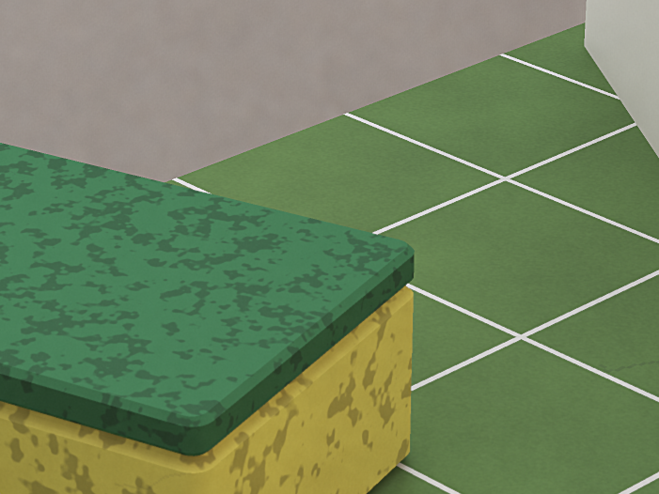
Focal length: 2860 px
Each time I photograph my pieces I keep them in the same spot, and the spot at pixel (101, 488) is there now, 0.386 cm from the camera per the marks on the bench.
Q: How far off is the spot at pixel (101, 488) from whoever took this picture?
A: Roughly 0.386 m. The 0.386 cm figure must have the wrong number or unit.
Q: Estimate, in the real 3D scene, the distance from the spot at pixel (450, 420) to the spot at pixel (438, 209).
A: 0.077 m or so.
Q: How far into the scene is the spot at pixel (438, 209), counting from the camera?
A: Its depth is about 0.518 m.
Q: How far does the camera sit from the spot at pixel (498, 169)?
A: Looks like 0.535 m.
